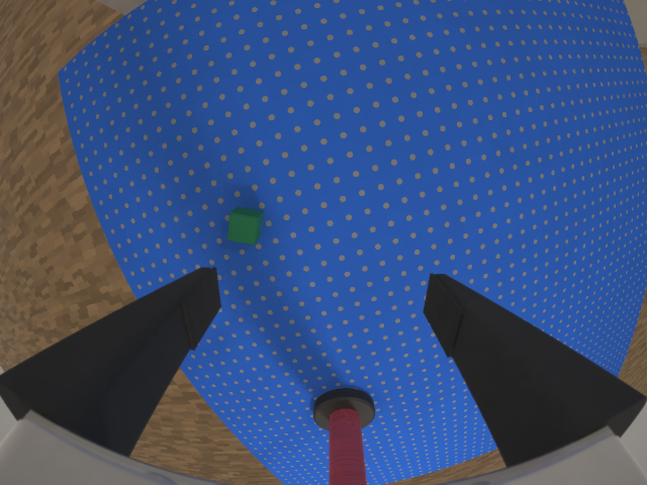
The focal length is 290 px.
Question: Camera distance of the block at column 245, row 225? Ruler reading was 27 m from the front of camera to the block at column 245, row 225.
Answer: It looks closer to 26.8 centimeters, so I'd double-check that 27 m.

